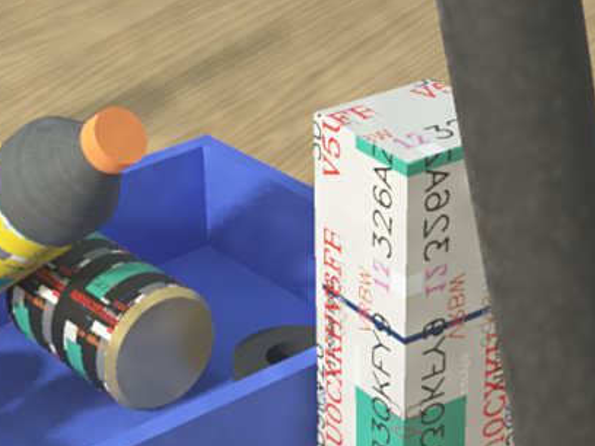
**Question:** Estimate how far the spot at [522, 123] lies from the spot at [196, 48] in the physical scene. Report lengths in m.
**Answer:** approximately 0.95 m

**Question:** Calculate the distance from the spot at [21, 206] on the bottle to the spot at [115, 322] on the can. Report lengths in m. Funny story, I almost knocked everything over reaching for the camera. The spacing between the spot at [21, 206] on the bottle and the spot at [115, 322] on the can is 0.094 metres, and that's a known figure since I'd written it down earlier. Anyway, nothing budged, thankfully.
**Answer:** 0.094 m

